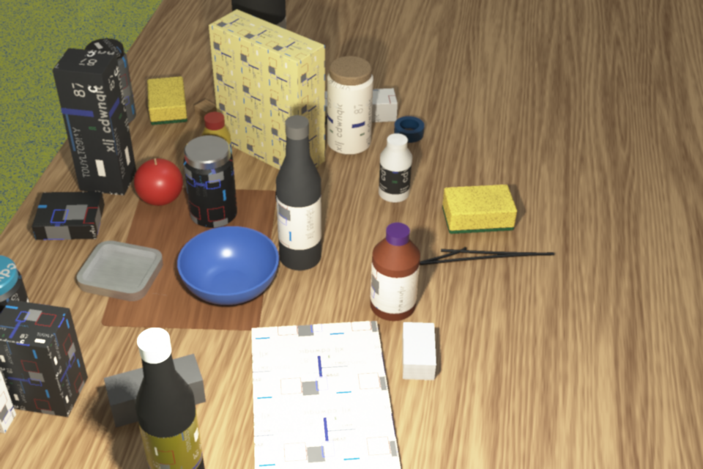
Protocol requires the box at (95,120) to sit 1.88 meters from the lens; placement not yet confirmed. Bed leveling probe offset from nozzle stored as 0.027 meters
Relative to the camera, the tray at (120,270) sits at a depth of 1.283 meters.
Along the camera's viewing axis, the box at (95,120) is 1.322 meters out.
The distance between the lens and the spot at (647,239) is 1.357 meters.
